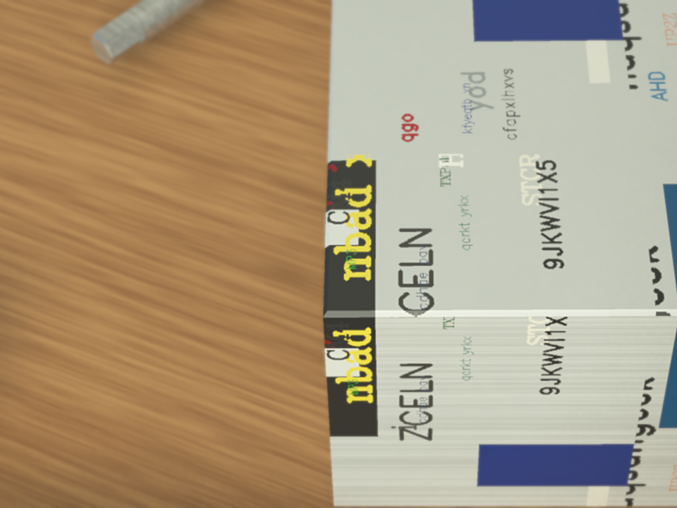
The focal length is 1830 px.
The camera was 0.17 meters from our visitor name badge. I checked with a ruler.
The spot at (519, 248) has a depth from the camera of 0.316 meters.
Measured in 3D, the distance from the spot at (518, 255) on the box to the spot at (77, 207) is 0.129 meters.
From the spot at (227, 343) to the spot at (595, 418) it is 0.087 meters.
